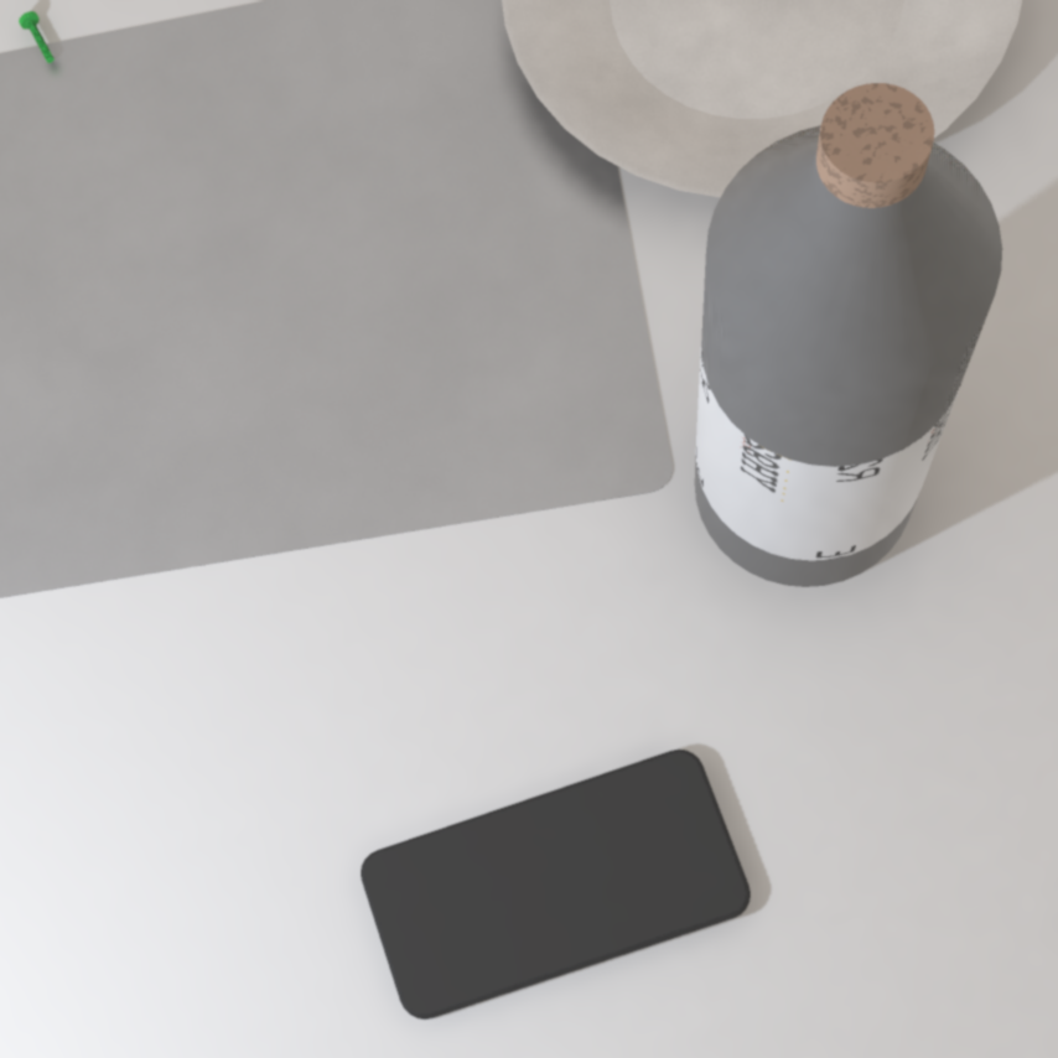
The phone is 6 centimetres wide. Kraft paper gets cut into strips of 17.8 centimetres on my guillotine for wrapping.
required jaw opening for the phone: 6 centimetres
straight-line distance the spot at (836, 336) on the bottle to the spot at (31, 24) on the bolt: 43 centimetres
